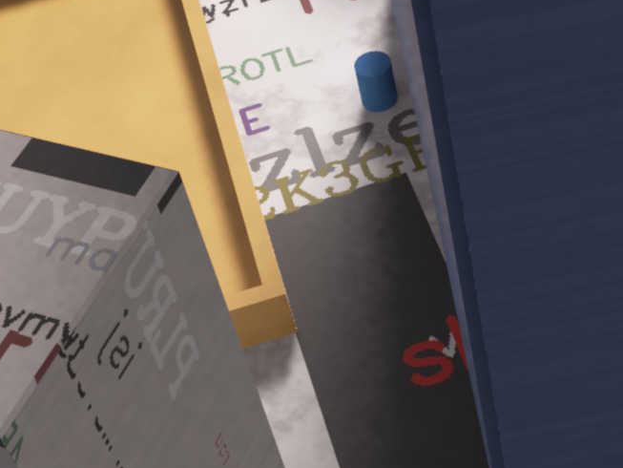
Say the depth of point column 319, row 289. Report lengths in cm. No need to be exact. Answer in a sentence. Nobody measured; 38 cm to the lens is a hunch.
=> The z-distance from the camera to point column 319, row 289 is 52 cm.
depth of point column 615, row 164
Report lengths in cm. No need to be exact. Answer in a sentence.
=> In camera coordinates, point column 615, row 164 has a depth of 33 cm.
